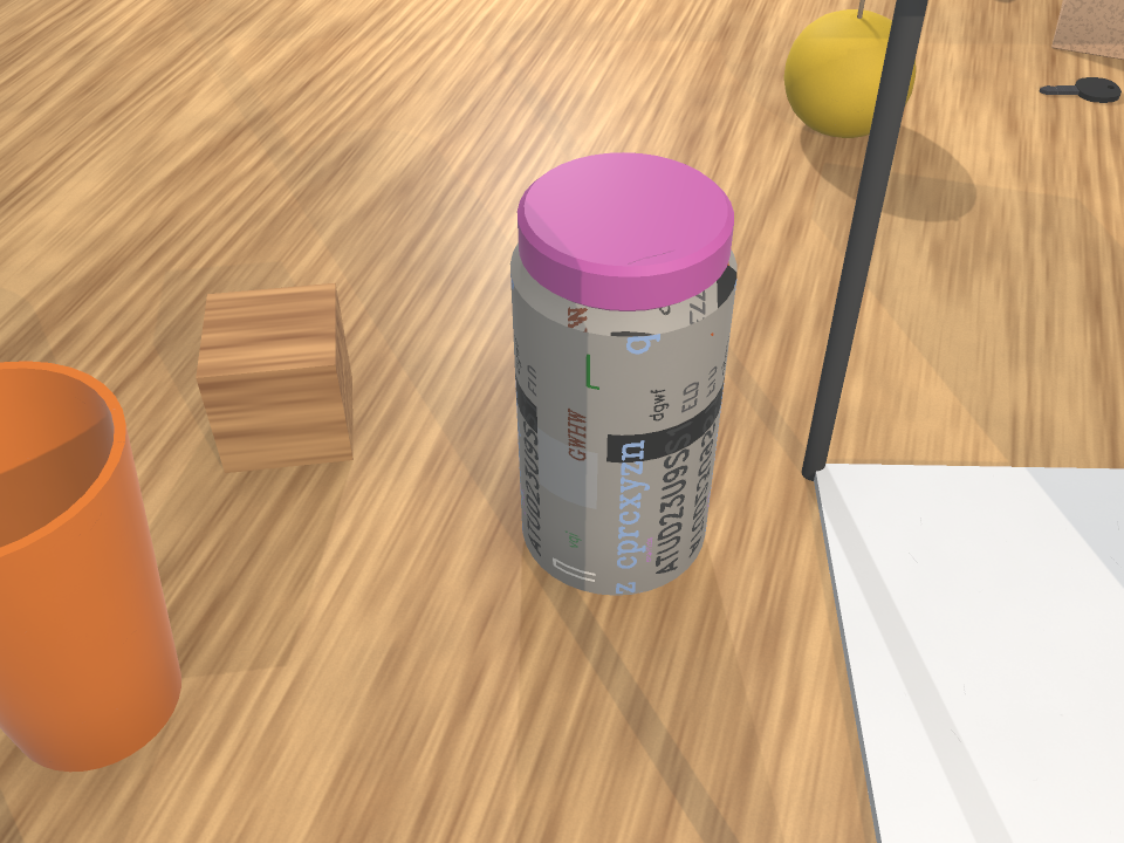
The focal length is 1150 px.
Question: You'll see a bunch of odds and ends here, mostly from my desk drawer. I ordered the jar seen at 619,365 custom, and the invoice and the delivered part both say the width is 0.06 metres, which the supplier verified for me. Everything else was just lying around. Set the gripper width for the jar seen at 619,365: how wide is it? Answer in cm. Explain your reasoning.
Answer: Actual size ≈ 6.0 cm (as stated)
Answer: 6.0 cm
